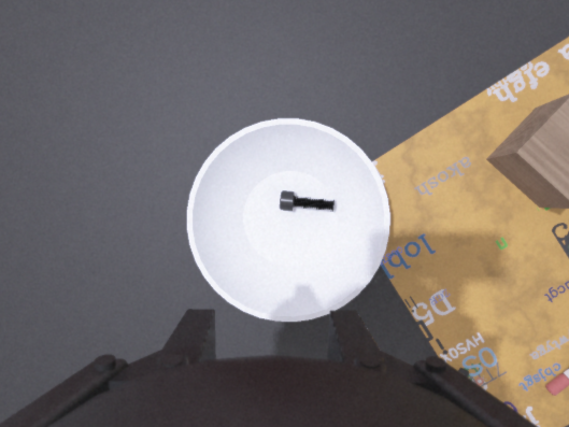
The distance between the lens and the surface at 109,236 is 29.3 cm.
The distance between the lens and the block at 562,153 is 22.8 cm.
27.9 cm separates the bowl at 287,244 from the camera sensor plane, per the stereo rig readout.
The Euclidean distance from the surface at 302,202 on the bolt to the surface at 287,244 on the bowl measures 3 cm.
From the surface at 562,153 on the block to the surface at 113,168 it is 26.1 cm.
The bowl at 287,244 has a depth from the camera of 27.9 cm.
